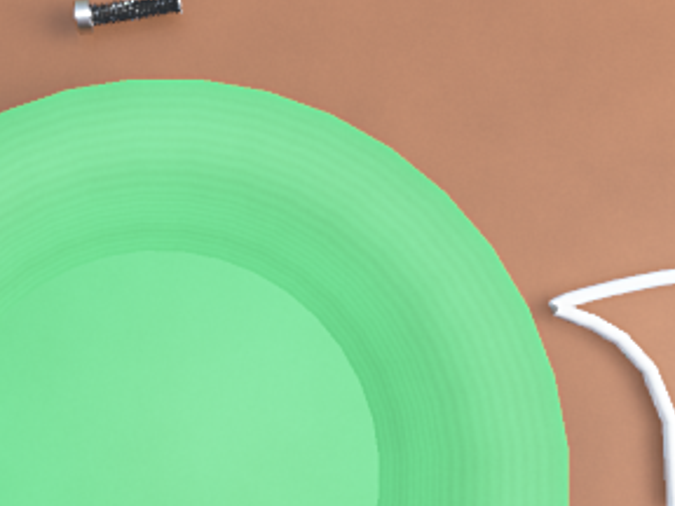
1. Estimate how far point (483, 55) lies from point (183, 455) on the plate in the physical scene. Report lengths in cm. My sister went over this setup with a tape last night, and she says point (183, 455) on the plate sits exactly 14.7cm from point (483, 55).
14.7cm
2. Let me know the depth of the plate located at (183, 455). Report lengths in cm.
29.3cm
